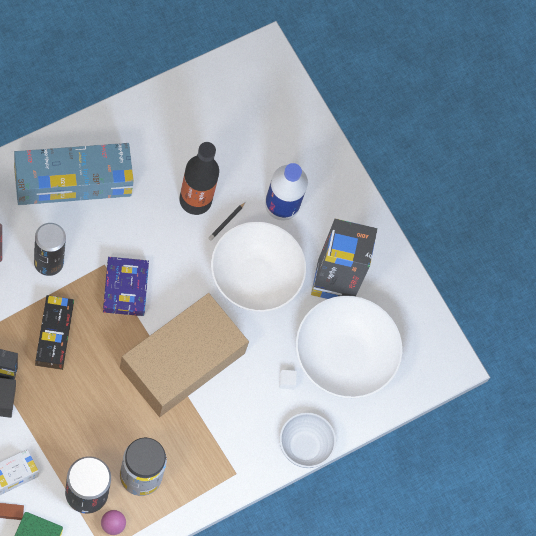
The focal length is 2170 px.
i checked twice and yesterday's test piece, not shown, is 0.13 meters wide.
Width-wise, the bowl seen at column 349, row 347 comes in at 0.19 meters.
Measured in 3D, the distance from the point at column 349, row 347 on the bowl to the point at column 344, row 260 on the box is 0.22 meters.
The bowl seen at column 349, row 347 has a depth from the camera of 3.86 meters.
